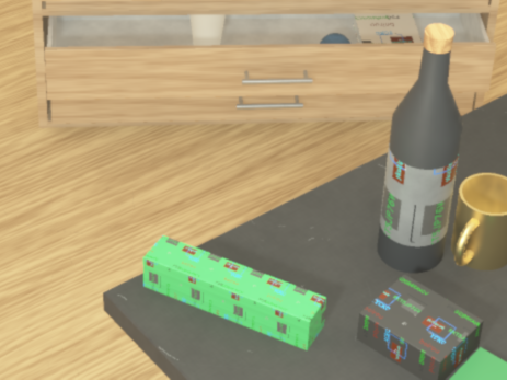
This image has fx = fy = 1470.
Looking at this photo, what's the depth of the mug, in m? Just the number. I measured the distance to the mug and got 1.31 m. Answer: 1.31
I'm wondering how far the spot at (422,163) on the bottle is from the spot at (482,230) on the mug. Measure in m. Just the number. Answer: 0.1
